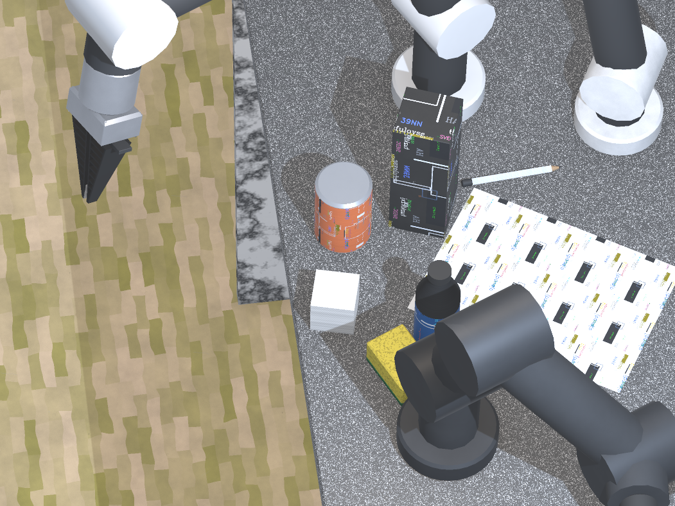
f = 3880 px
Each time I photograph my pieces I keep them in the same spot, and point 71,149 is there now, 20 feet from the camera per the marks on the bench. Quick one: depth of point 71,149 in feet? 20 feet
